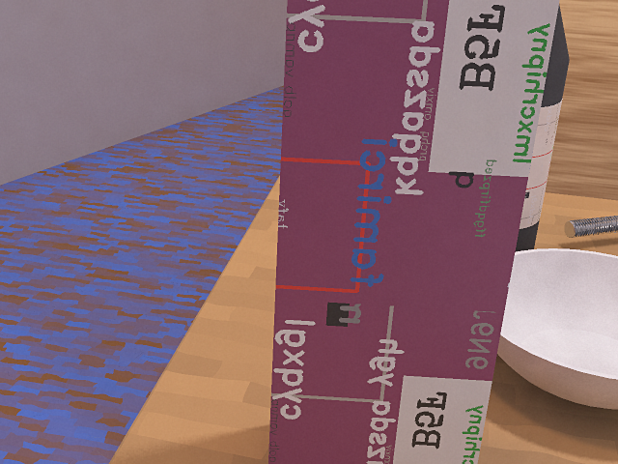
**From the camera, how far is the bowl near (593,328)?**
The camera is separated from the bowl near (593,328) by 47.7 centimetres.

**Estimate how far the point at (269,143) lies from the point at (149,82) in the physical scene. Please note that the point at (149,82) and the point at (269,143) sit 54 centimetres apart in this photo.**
The straight-line distance between the point at (149,82) and the point at (269,143) is 54 centimetres.

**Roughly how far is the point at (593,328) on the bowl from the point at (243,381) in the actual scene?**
The vector from the point at (593,328) on the bowl to the point at (243,381) has a length of 20 centimetres.

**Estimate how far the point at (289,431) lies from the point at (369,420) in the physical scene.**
Measured point to point, the point at (369,420) and the point at (289,431) are 2.9 centimetres apart.

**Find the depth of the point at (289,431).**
The point at (289,431) sits 30.5 centimetres from the camera.

